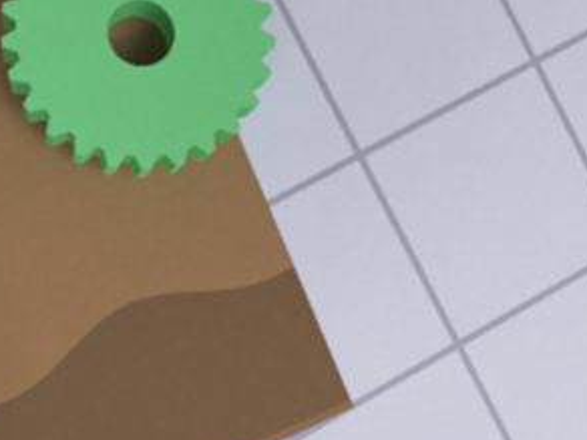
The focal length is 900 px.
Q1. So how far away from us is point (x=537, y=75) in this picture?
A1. 23.2 cm

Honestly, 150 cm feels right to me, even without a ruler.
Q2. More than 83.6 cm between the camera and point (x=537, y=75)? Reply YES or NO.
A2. NO

